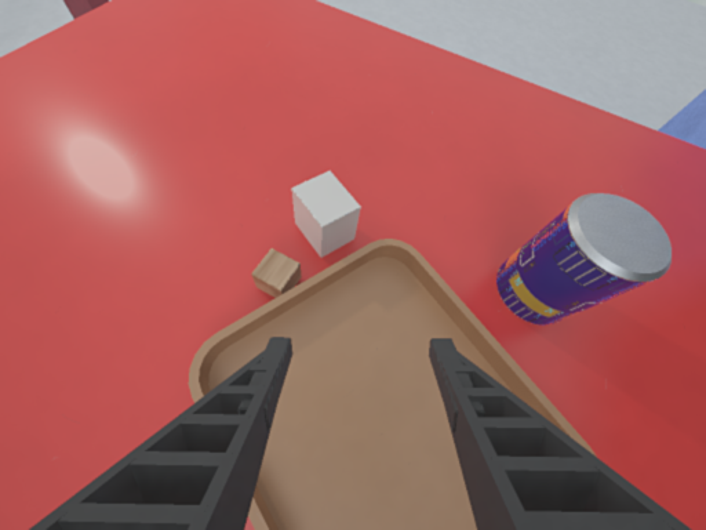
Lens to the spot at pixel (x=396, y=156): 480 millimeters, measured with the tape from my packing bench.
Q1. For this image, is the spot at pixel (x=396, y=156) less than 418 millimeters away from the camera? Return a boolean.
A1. False

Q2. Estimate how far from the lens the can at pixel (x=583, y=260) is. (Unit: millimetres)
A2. The can at pixel (x=583, y=260) sits 269 millimeters from the camera.

